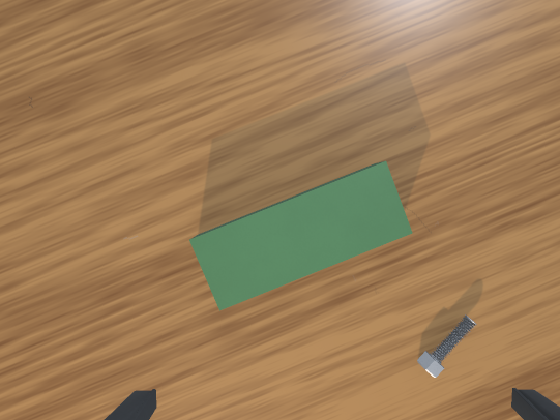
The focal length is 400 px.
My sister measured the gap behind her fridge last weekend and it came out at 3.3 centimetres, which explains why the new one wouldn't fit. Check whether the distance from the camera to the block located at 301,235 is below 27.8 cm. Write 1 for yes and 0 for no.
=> 1
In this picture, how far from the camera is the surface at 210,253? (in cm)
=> 19.3
